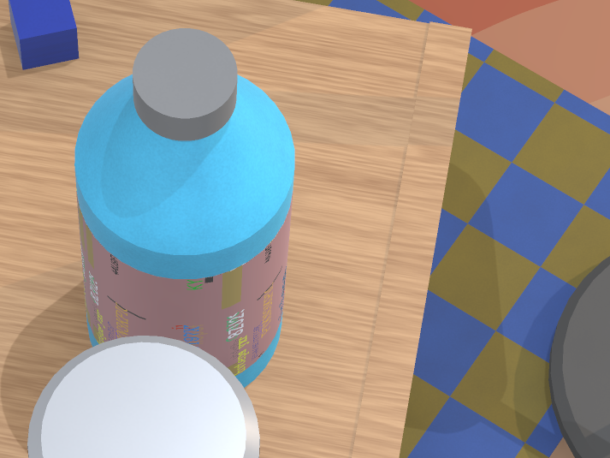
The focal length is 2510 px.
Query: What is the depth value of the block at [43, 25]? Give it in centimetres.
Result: 88.7 centimeters.
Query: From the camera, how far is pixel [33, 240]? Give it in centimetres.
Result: 87.1 centimeters.
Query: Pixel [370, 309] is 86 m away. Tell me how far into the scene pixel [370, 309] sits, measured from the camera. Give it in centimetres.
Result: Roughly 86.4 centimeters. The 86 m figure must have the wrong number or unit.
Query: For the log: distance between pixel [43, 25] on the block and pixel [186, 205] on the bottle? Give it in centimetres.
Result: 17.5 centimeters.
